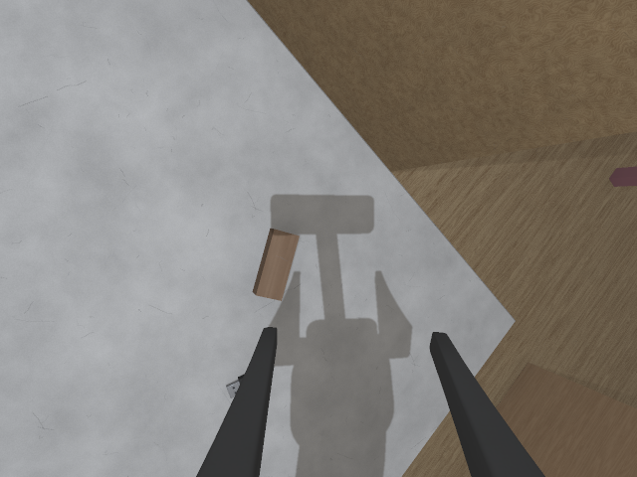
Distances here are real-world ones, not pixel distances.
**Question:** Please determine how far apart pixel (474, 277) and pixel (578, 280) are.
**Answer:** 1560 millimetres

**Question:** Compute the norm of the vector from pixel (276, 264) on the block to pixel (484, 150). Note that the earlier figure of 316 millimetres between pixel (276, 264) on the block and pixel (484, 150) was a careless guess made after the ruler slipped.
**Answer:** 673 millimetres

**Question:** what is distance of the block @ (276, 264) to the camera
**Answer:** 352 millimetres

